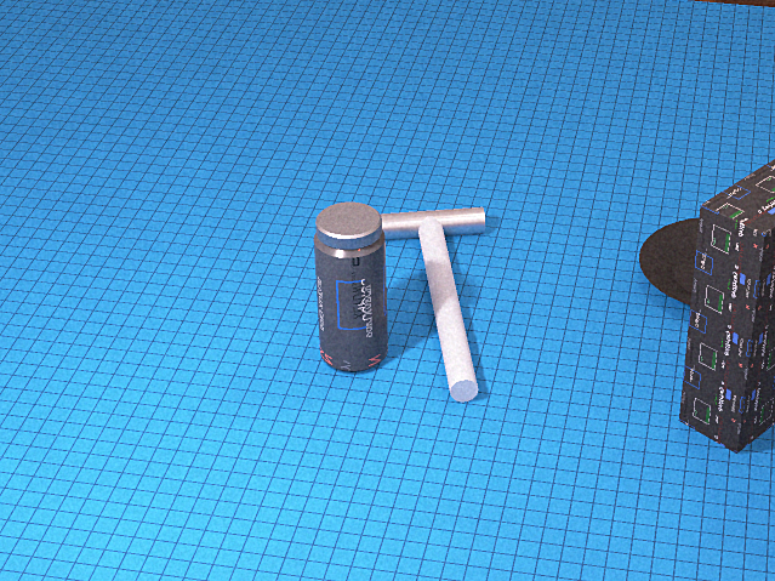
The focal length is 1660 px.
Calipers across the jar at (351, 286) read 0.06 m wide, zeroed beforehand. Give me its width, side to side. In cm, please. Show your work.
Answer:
Actual size ≈ 6.0 cm (from the question)
No estimate is needed, so the answer is 6.0 cm.
